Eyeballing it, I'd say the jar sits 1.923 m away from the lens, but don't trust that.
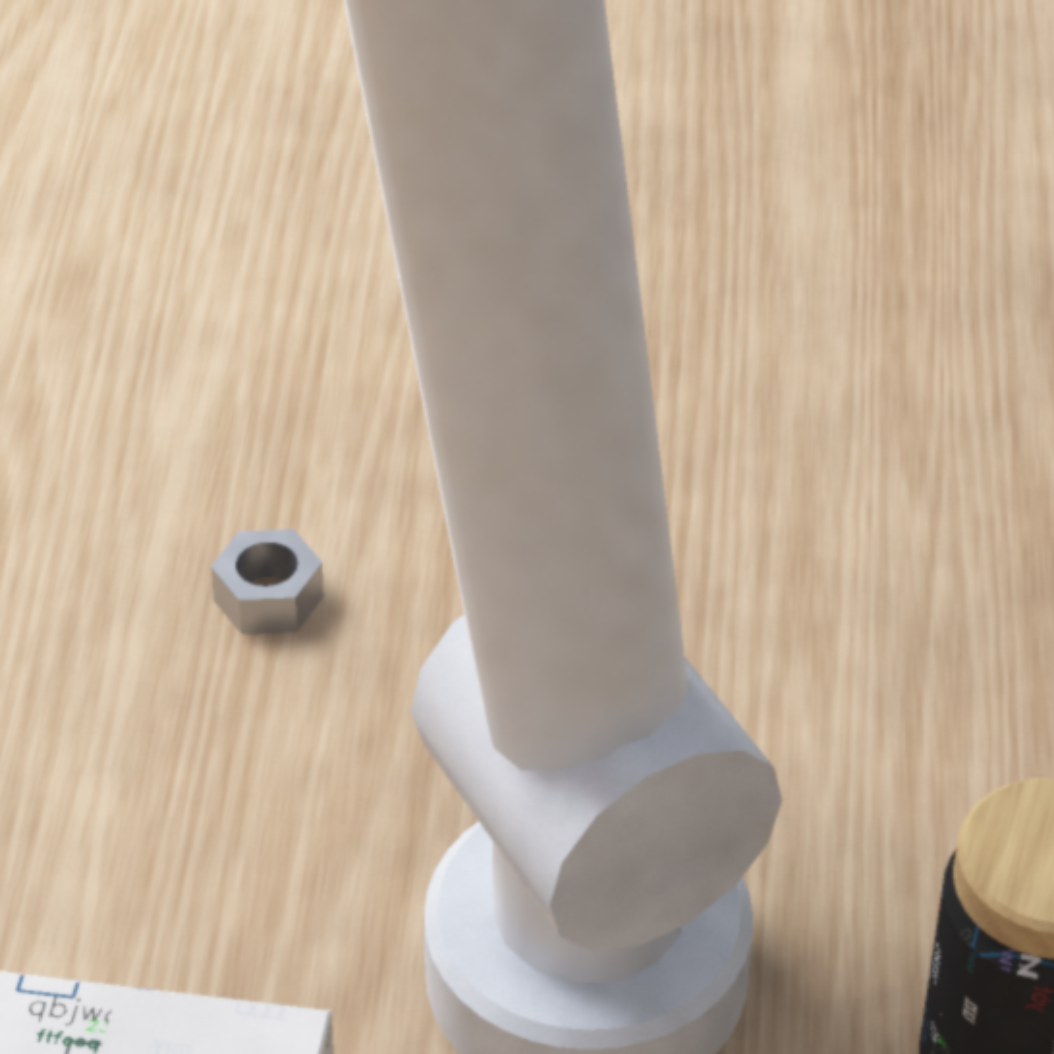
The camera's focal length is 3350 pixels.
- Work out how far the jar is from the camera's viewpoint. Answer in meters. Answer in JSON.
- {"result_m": 0.921}
